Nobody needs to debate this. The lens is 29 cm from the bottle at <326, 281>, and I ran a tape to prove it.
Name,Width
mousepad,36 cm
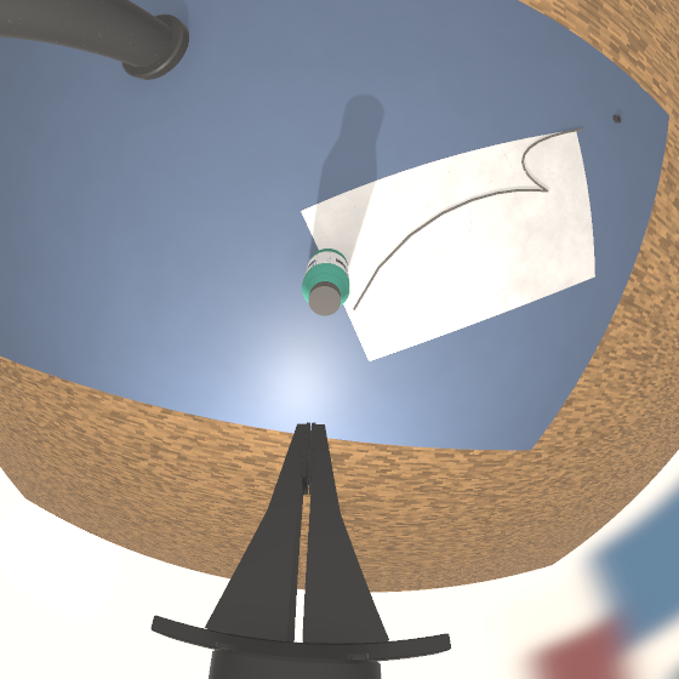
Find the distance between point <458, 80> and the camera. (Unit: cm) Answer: around 25.6 cm
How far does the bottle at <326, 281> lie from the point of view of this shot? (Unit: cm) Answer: 29 cm
